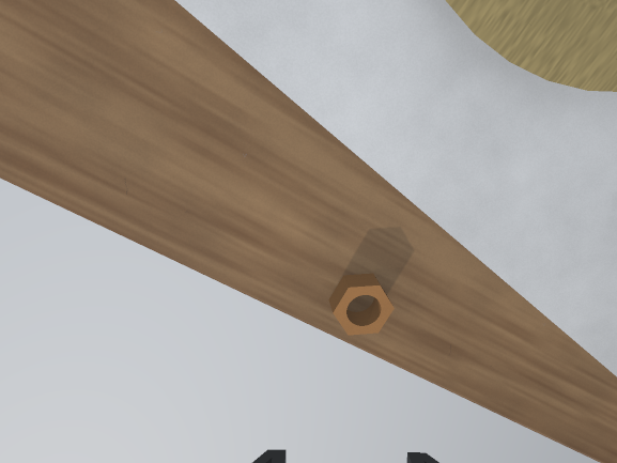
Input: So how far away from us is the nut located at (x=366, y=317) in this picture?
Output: Roughly 23.7 cm from the viewpoint.
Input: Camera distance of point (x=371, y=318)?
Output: About 23.4 cm.
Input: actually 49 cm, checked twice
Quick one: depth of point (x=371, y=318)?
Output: 49 cm.
